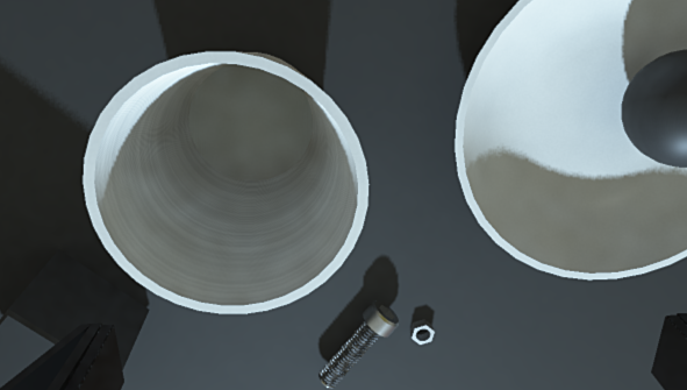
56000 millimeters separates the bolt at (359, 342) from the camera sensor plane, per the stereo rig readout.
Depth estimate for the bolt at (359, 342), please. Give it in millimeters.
I think there's been a mix-up: it looks like 260 millimeters, not 56000 millimeters.
